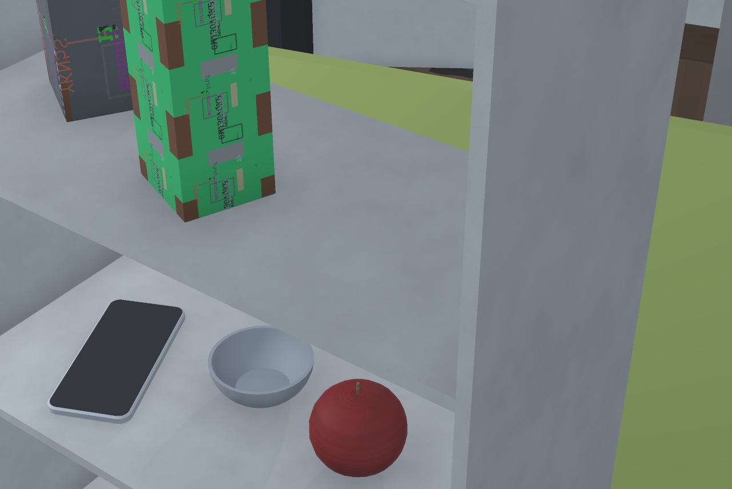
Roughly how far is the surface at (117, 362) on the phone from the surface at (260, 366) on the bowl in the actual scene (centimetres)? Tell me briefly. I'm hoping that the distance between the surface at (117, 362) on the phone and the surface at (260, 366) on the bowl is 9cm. Somewhere around 12.1cm.
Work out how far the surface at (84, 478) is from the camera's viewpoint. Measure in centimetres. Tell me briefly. Close to 124.7cm.
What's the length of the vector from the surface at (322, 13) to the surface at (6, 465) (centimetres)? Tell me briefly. Estimated: 283.2cm.
